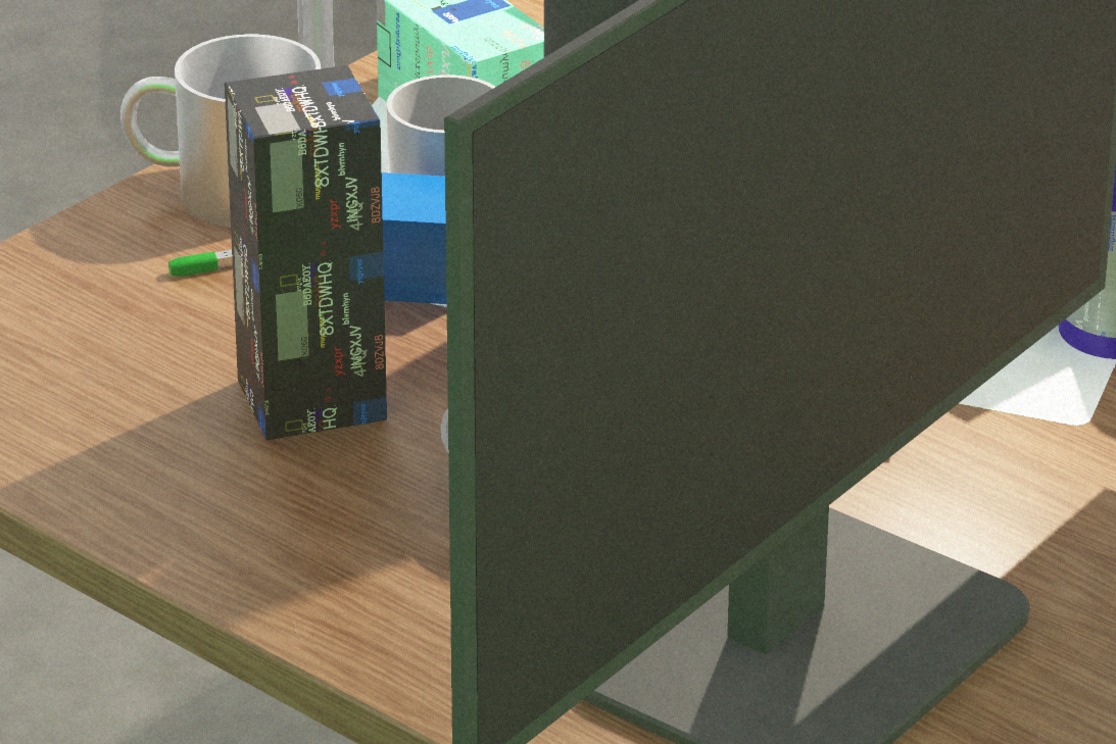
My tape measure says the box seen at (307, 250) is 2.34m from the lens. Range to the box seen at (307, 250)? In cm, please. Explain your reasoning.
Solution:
Distance from the camera: about 234.0 cm (your figure)
No estimate is needed, so the answer is 234.0 cm.
